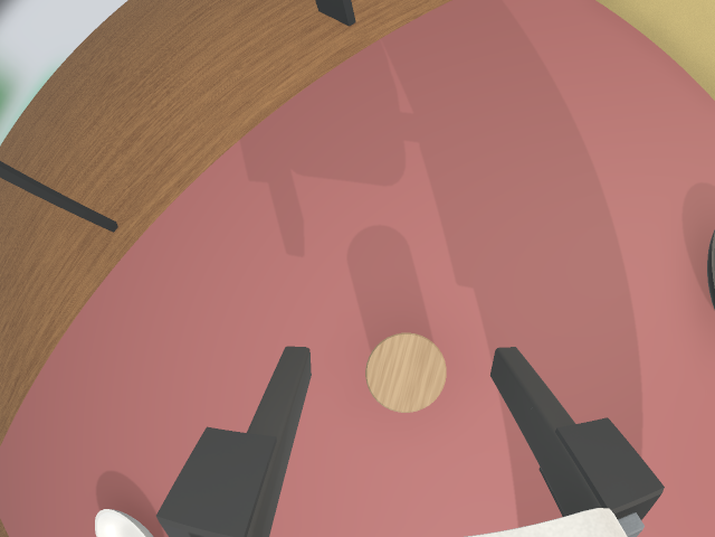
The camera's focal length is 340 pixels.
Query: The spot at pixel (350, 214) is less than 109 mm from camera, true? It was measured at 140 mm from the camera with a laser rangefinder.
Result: nope
